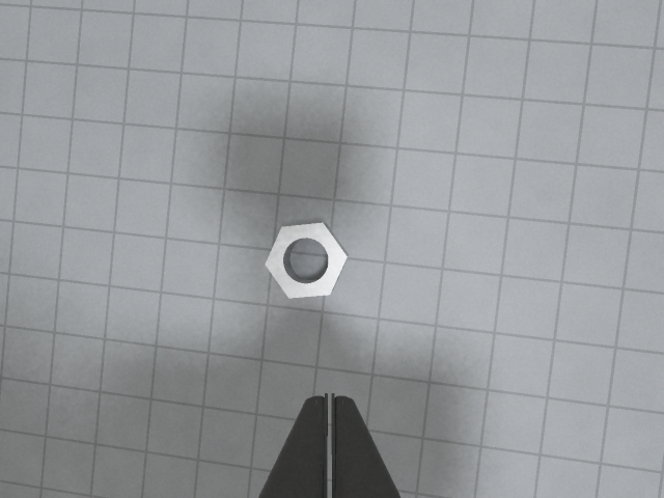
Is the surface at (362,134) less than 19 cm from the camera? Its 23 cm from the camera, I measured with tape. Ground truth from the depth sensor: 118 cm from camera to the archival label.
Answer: Nope.
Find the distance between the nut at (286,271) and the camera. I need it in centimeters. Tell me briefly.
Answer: Relative to the camera, the nut at (286,271) sits at a depth of 22 cm.
